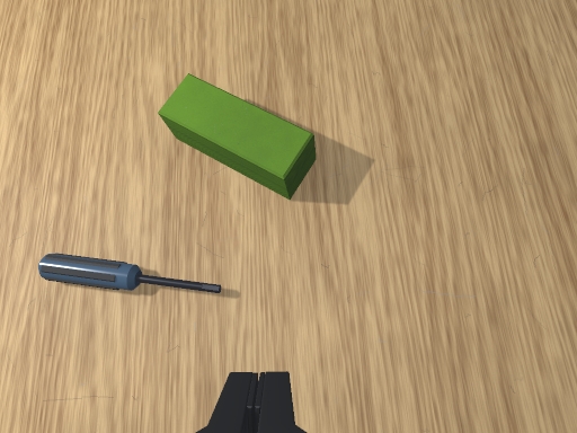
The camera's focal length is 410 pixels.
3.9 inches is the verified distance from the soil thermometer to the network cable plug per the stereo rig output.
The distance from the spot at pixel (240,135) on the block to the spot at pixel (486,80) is 6.4 inches.
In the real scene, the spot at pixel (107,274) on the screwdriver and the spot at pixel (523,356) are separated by 8.9 inches, point to point.
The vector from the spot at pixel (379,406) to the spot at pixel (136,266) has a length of 6 inches.
